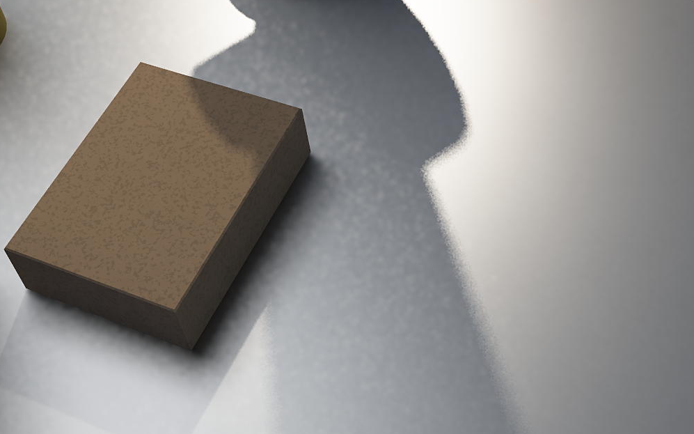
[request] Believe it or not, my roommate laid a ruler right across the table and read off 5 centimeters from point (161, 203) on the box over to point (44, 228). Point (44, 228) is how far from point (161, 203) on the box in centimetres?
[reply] It's 5 centimeters, as stated.
